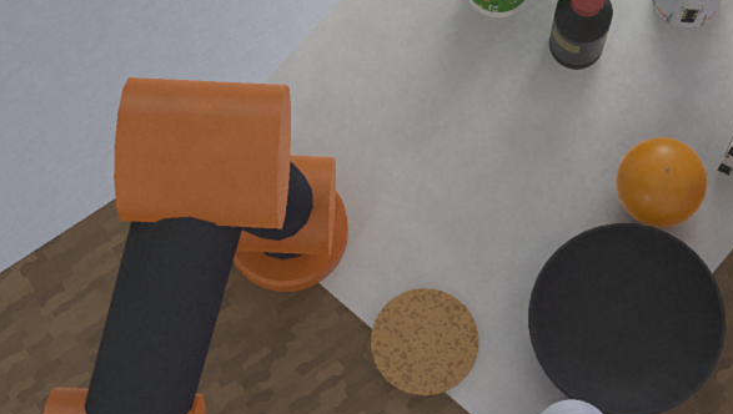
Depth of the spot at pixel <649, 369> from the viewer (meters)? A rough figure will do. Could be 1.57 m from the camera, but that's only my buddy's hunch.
That's 1.72 m.
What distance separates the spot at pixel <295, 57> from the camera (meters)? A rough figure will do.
1.81 m from the camera.
